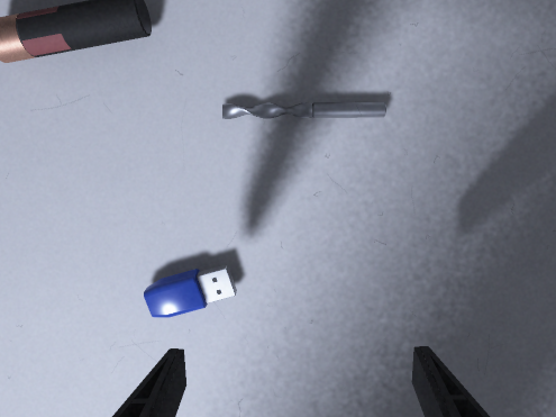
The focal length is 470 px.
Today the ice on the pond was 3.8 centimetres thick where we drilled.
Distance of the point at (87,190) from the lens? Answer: approx. 18.1 centimetres
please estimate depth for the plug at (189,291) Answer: approx. 18.1 centimetres
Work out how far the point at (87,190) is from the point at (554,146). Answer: approx. 17.7 centimetres
